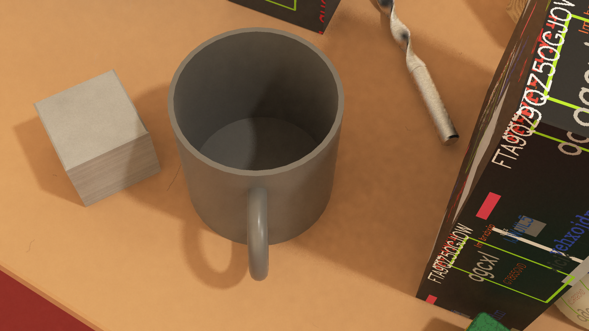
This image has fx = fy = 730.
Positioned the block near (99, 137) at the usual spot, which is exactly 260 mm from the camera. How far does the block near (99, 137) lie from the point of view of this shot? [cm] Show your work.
Distance from the camera = 26.0 cm (as stated)
Answer: 26.0 cm
